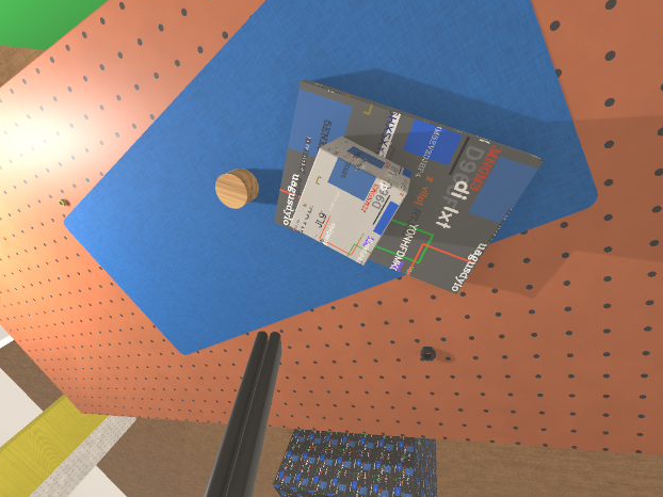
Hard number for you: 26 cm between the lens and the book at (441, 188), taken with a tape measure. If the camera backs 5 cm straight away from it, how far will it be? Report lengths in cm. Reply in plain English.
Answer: Going by the figure you gave, it's 31 cm.
